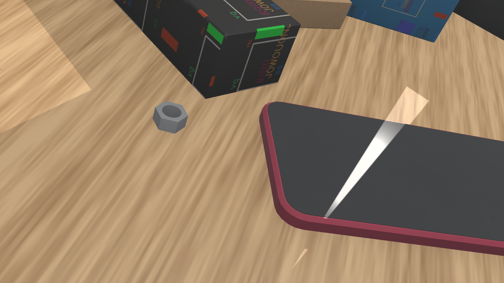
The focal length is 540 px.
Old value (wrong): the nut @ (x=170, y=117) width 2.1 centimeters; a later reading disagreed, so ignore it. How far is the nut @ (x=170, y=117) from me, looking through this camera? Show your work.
True size ≈ 1.4 cm
Opposite edges: (153, 113), (186, 121)
Size in the image = √((186 - 153)² + (121 - 113)²) = 34 px
Distance from the camera = focal length · true size / size in the image = 540 · 1.4 / 34 = 22.2 cm
